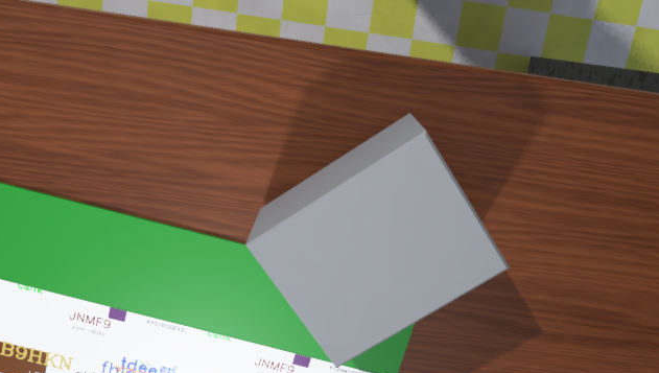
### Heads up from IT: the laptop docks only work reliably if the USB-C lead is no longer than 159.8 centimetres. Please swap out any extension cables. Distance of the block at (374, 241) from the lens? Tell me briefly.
Roughly 20.4 centimetres.

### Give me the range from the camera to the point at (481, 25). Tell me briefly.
Close to 81.2 centimetres.

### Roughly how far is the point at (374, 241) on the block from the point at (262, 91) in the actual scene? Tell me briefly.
Straight line: 7.7 centimetres.

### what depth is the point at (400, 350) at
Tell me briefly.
Maybe 26.4 centimetres.

